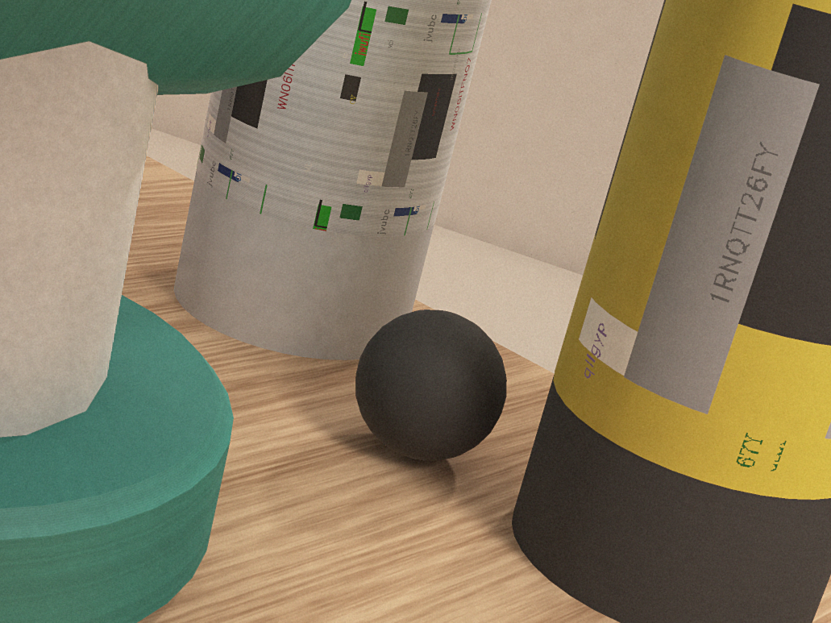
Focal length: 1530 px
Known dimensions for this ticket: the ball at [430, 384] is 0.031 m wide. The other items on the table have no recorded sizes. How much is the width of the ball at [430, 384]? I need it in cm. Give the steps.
True size ~ 3.1 cm (your figure)
So the width is 3.1 cm.
